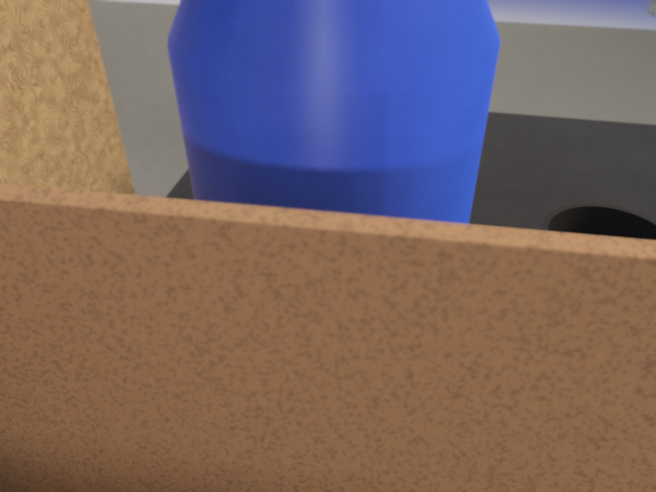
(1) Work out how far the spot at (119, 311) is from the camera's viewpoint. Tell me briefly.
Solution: 13 cm, roughly.
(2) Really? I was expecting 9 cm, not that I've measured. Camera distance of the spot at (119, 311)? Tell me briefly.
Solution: Close to 13 cm.
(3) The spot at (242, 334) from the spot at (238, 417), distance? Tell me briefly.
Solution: approx 3 cm
